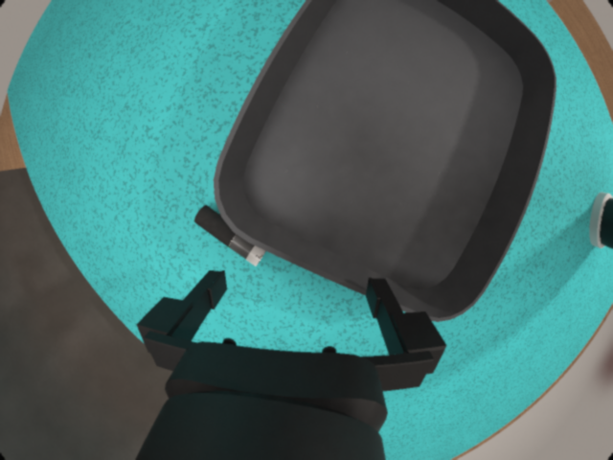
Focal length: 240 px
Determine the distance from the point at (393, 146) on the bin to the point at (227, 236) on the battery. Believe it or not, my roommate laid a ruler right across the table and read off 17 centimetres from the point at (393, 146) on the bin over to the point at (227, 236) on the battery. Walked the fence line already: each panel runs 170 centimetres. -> 17 centimetres.
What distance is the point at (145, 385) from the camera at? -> 42.6 centimetres.
